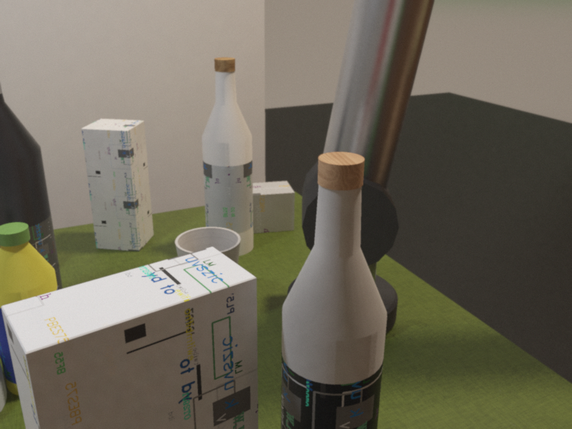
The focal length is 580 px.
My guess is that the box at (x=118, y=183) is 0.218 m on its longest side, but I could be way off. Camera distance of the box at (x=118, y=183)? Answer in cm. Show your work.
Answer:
True size ≈ 20.7 cm
Endpoints: (112, 119), (123, 250)
Size in pixels = sqrt((123 - 112)^2 + (250 - 119)^2) = 131 px
Distance = focal length * true size / size in pixels = 580 * 20.7 / 131 = 91.6 cm
